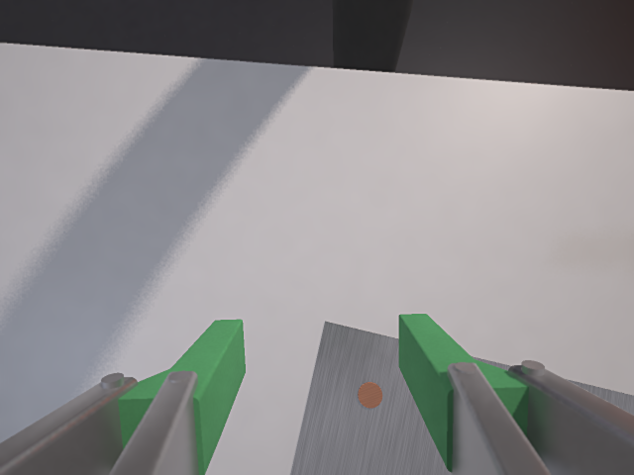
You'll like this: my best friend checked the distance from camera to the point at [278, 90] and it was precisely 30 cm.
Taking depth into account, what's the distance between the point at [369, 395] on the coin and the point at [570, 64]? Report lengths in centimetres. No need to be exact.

107 cm

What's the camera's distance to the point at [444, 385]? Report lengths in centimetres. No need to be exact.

8 cm

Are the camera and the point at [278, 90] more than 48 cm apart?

No

